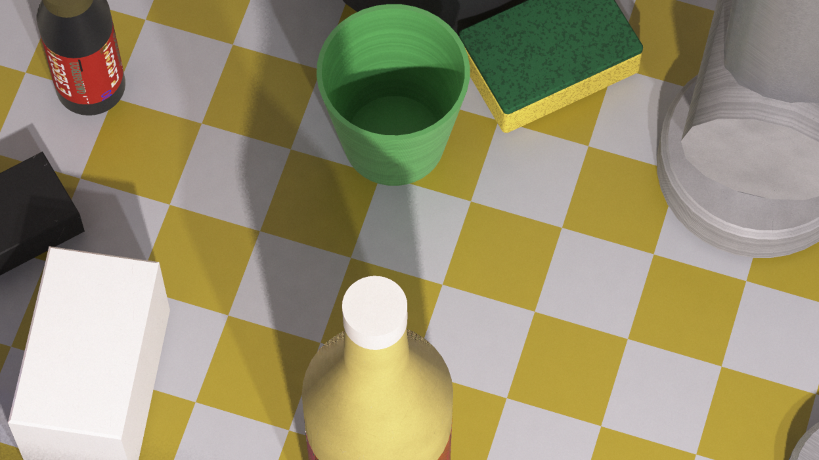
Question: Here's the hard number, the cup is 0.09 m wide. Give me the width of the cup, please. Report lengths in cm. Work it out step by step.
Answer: True span ~ 9.0 cm (your figure)
There's nothing to calculate: the width is 9.0 cm.
